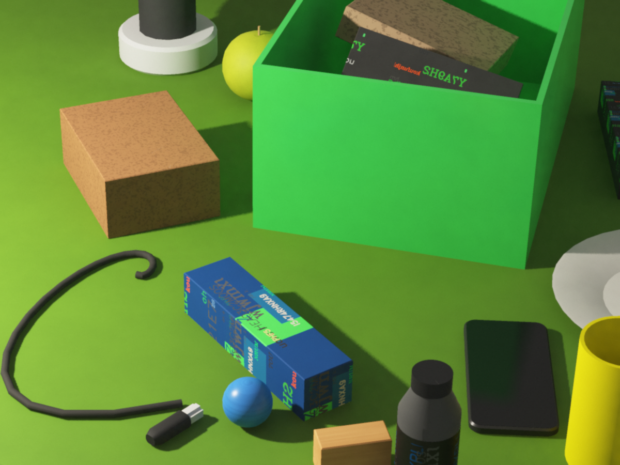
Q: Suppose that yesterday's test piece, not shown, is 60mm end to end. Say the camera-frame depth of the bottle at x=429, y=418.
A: 1158mm
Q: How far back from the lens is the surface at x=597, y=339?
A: 1230mm
